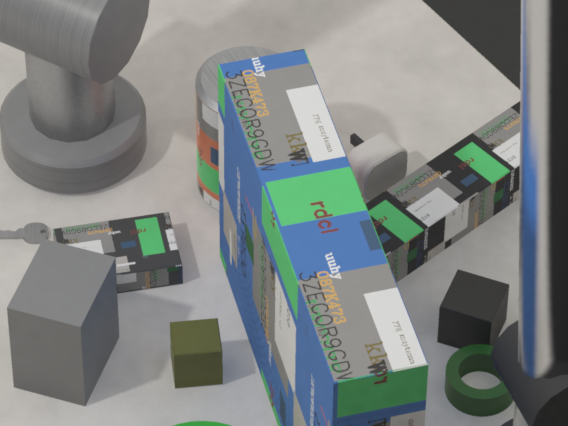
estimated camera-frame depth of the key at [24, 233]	225 centimetres
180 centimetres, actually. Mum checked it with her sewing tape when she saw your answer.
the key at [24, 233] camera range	180 centimetres
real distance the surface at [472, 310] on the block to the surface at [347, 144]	17 centimetres
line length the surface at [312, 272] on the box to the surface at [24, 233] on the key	28 centimetres
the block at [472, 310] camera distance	172 centimetres
